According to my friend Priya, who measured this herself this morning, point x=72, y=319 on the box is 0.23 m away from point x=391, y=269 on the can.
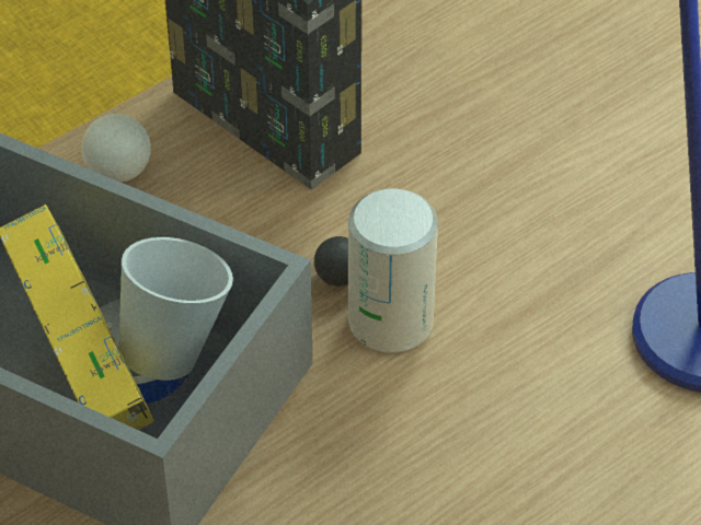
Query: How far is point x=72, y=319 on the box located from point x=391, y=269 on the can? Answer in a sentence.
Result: Taking depth into account, point x=72, y=319 on the box and point x=391, y=269 on the can are 0.23 m apart.
